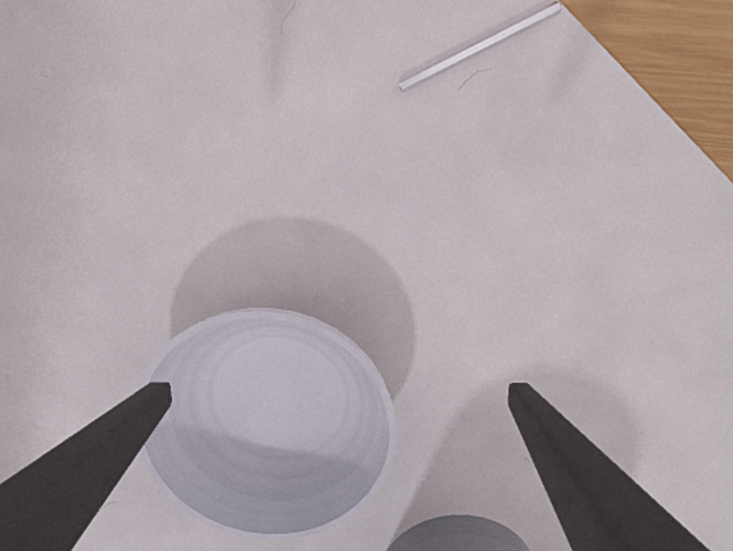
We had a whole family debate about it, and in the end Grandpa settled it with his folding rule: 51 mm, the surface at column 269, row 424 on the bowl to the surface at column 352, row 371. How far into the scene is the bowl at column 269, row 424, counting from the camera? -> approx. 229 mm
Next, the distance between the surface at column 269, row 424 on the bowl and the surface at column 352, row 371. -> 51 mm
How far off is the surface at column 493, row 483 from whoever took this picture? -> approx. 240 mm
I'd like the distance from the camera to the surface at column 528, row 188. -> approx. 197 mm
